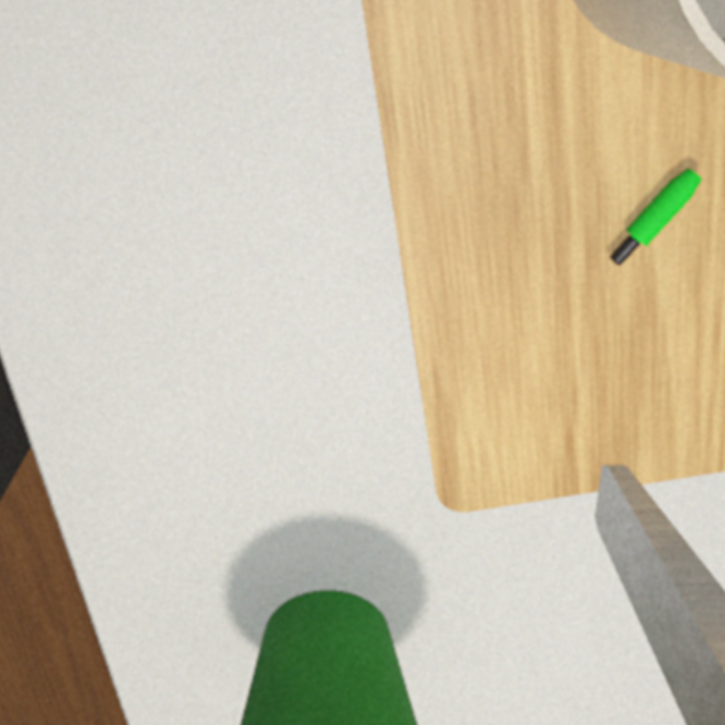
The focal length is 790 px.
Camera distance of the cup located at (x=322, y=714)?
29.1 centimetres
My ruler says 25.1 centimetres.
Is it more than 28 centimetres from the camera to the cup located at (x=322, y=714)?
no
